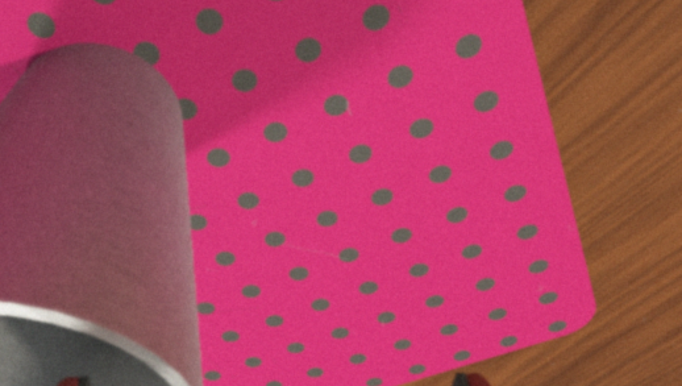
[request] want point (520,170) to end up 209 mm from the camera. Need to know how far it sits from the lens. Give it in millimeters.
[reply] 241 mm
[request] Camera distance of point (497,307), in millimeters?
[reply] 289 mm
